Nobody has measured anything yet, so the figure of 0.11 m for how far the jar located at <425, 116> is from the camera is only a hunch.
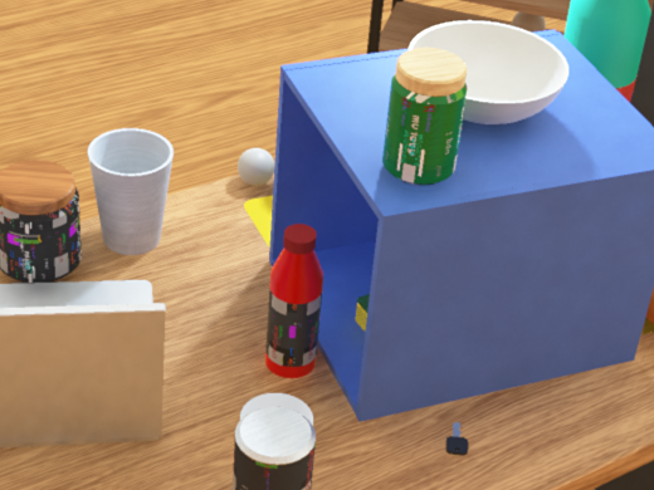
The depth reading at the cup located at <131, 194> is 1.5 m.
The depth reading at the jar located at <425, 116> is 1.22 m.
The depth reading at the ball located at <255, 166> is 1.65 m.
